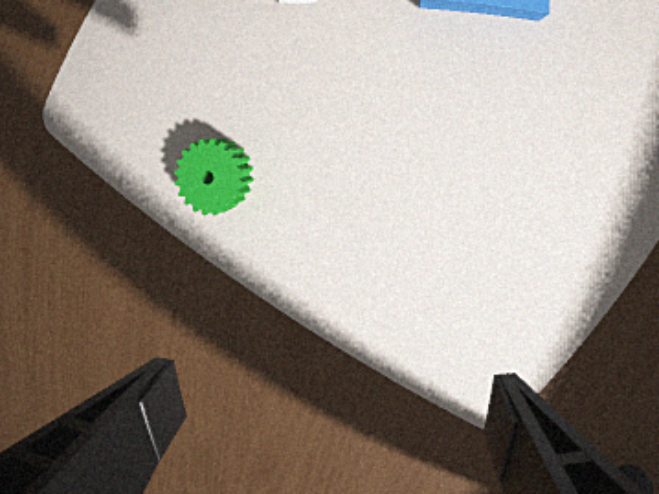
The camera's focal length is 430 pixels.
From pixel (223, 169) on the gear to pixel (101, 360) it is 21 cm.
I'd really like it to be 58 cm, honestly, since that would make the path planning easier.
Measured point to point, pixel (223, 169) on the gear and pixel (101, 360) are 21 cm apart.
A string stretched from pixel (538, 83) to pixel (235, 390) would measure 30 cm.
